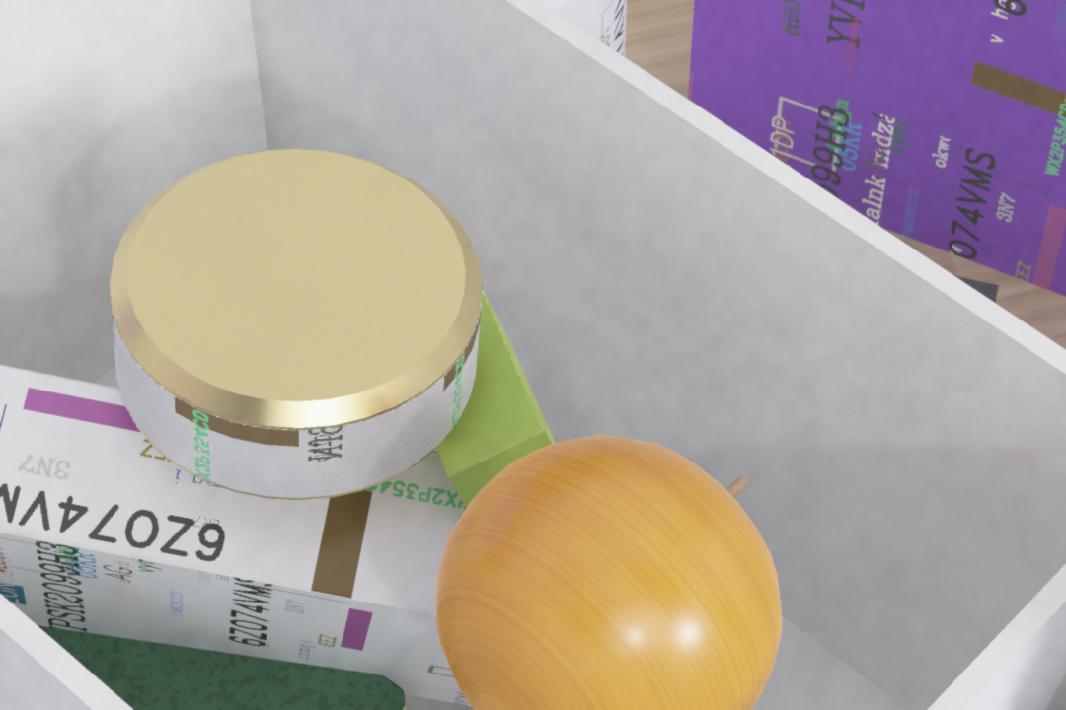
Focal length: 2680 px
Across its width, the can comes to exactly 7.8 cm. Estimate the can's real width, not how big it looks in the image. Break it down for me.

True size ≈ 7.8 cm, as given
No estimate is needed, so the answer is 7.8 cm.
